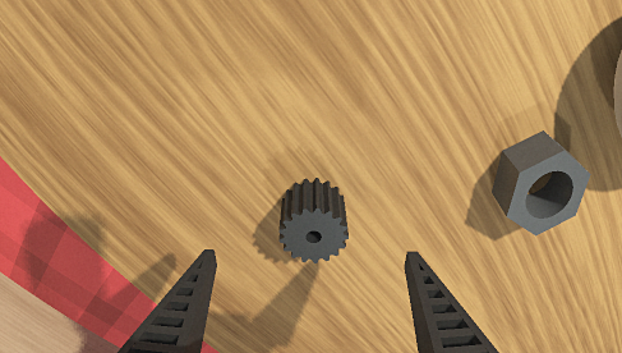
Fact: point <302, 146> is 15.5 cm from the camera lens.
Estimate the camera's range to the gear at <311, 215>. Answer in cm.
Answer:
Approx. 14.6 cm.
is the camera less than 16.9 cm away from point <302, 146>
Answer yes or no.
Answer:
Yes.
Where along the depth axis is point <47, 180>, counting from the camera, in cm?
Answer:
Approx. 16.2 cm.
